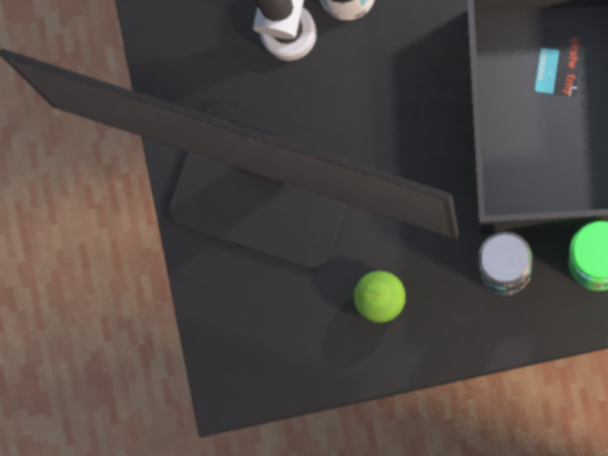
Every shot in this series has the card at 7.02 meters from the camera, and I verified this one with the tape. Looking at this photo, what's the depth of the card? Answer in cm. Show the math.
Depth ≈ 702.0 cm (from the question)
No estimate is needed, so the answer is 702.0 cm.
